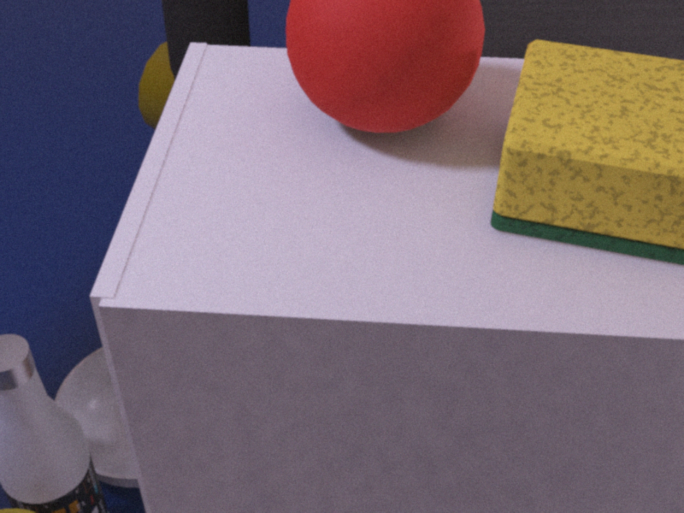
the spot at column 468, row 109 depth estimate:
13.9 in
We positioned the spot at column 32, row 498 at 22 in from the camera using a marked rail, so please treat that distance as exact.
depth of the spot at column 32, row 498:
22 in
